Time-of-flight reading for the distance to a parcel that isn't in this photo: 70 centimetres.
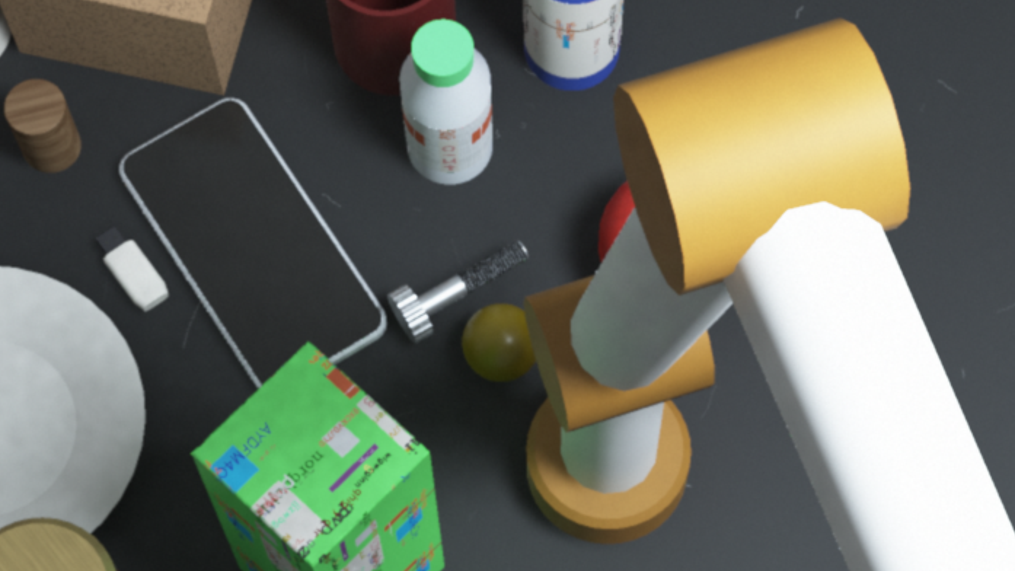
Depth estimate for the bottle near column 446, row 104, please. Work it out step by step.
Physical size ≈ 4.4 cm
Opposite edges: (403, 104), (490, 100)
Size in the image = √((490 - 403)² + (104 - 100)²) = 87 px
Focal length ≈ 2520 px
Distance = focal length × physical size / size in the image = 2520 × 4.4 / 87 = 127.4 cm
